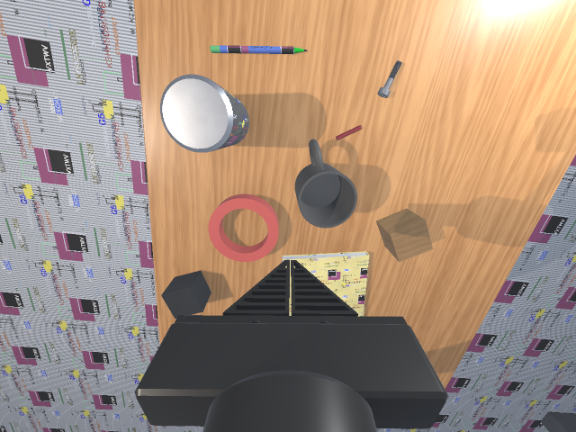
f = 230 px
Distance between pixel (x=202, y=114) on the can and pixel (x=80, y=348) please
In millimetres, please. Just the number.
1756
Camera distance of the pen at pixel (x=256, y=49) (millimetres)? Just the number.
285
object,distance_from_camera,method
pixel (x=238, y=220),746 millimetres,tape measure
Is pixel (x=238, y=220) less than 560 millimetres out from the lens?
No
